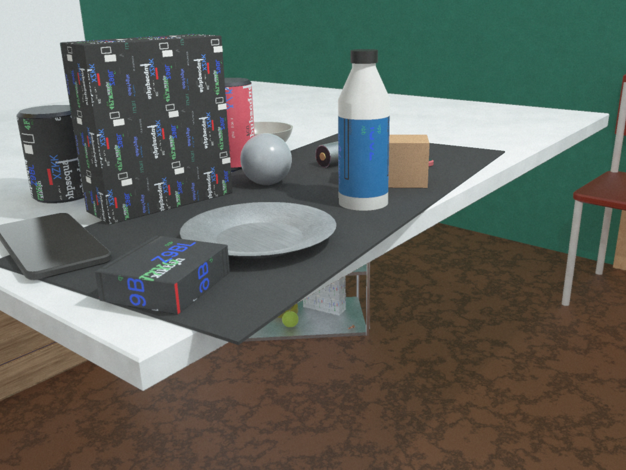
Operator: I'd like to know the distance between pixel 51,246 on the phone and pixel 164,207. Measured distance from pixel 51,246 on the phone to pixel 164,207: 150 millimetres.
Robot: 150 millimetres
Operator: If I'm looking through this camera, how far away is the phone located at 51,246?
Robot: 620 millimetres
